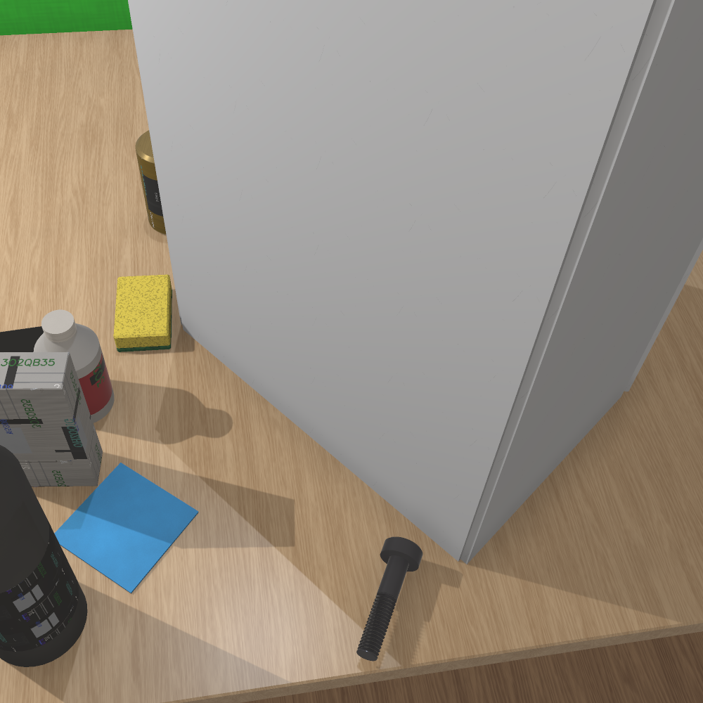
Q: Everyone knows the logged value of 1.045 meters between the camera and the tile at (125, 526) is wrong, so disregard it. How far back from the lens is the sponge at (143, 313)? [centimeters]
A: 97.4
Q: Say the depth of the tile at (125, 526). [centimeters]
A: 84.2
